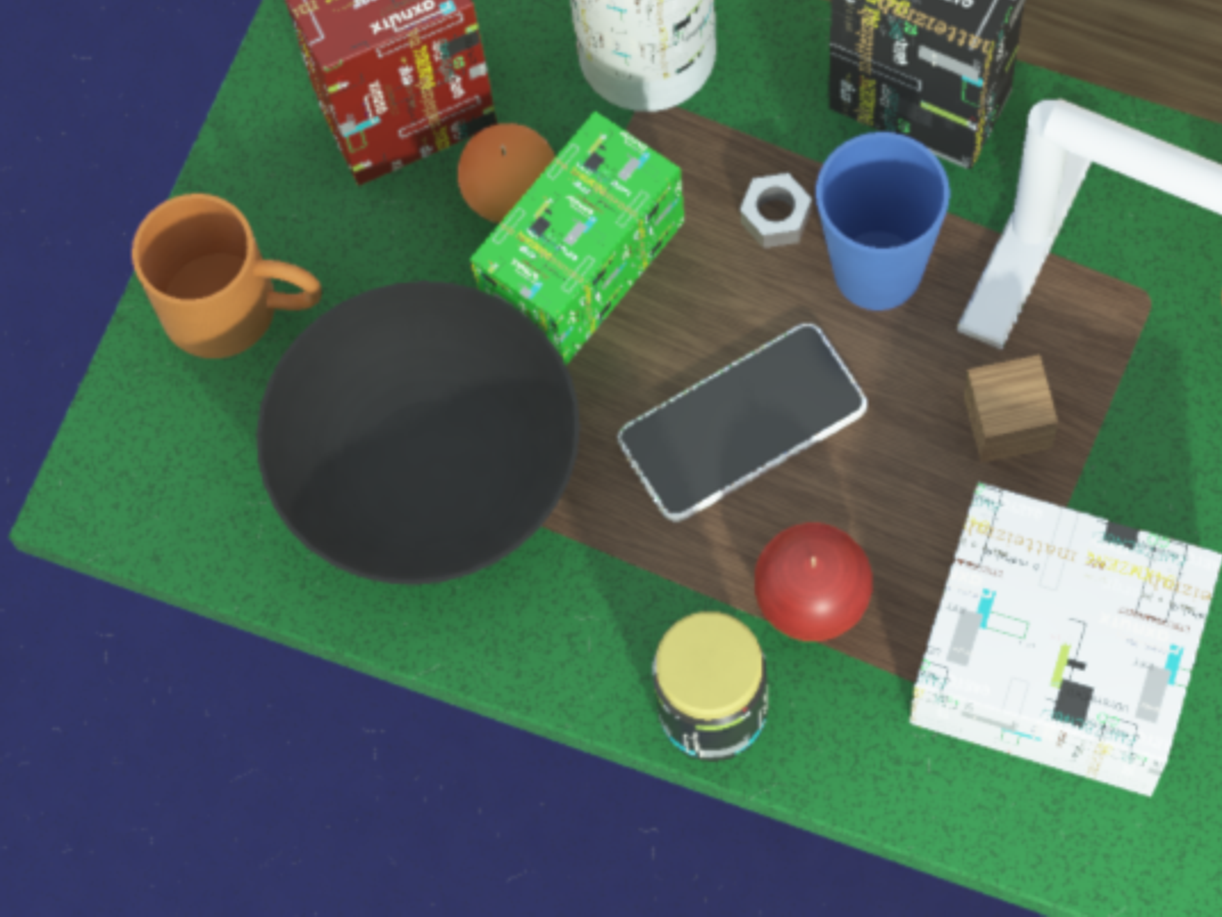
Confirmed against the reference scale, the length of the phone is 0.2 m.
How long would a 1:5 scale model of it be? That comes to 0.04 m.
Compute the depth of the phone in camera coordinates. That's 2.61 m.
